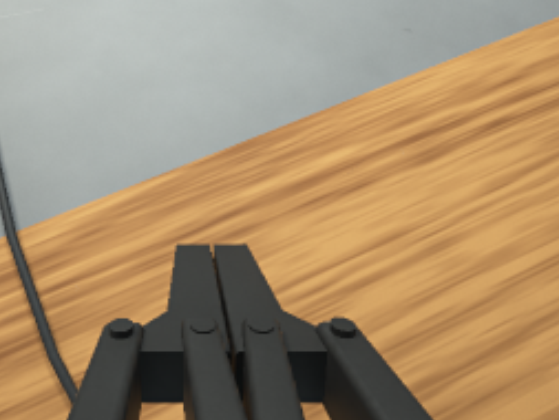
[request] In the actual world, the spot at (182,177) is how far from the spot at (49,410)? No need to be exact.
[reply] That's roughly 10 cm.
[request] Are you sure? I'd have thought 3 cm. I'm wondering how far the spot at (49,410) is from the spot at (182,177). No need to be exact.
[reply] I'd say 10 cm.
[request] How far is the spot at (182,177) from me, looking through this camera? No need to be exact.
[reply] Depth: 19 cm.
